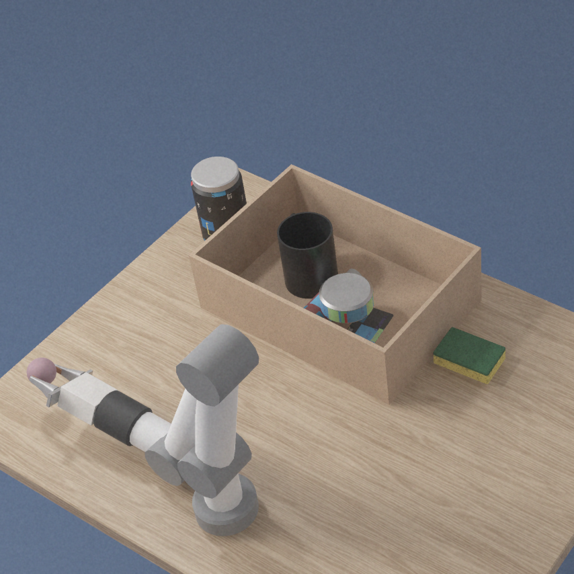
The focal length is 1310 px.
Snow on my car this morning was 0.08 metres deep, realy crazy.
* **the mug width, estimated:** 0.09 metres.
